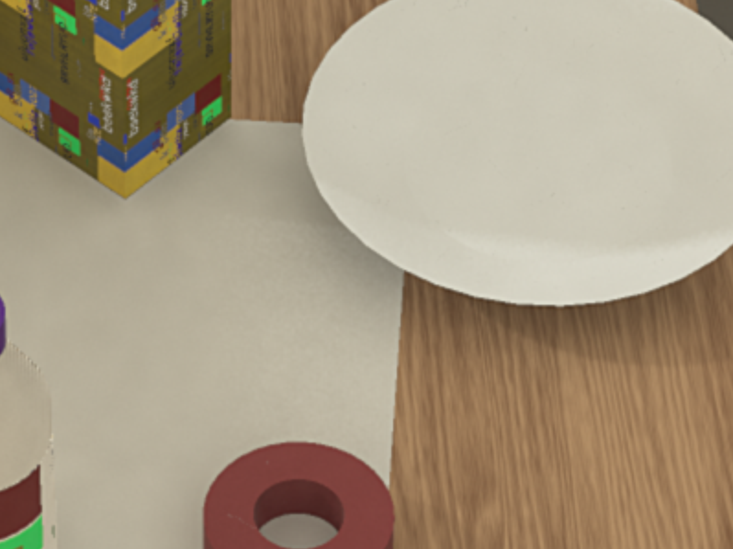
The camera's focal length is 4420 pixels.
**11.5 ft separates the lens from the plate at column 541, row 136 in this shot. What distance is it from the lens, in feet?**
11.5 ft

